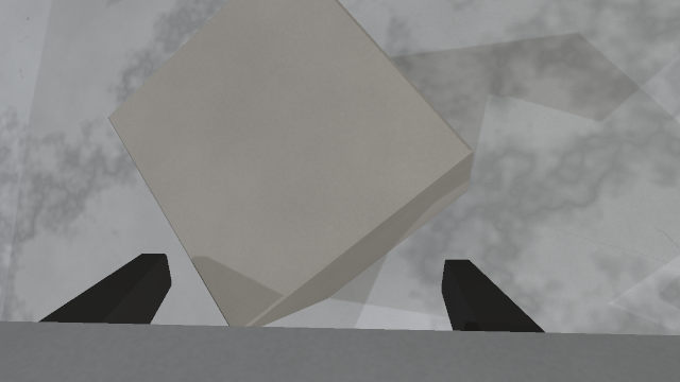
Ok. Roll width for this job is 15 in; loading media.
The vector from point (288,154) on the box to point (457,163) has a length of 1.7 in.
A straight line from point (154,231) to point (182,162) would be 4.5 in long.
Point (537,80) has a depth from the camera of 6.6 in.
